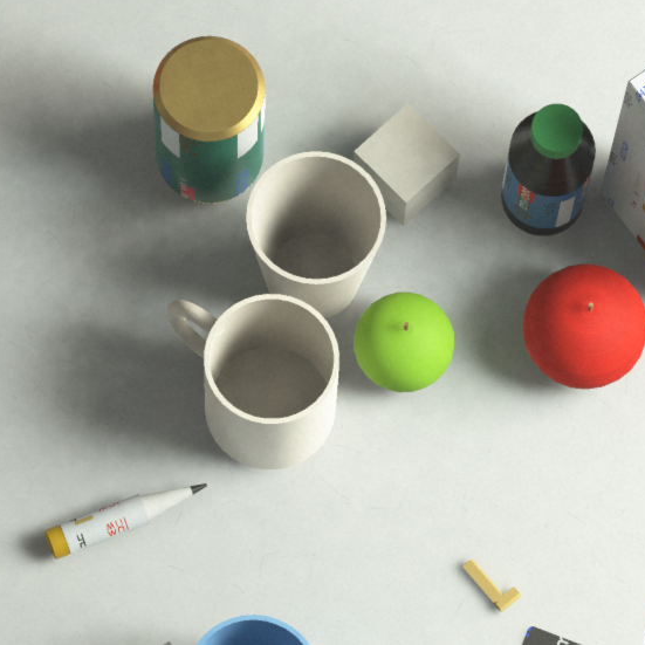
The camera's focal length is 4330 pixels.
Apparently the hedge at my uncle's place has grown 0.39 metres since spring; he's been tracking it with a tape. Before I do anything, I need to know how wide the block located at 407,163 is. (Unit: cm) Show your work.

Distance from the camera ≈ 260.8 cm
Opposite edges: (380, 187), (438, 134)
Size in pixels = √((438 − 380)² + (187 − 134)²) = 79 px
Physical size = distance from the camera × size in pixels ÷ focal length = 260.8 × 79 ÷ 4330 = 4.8 cm
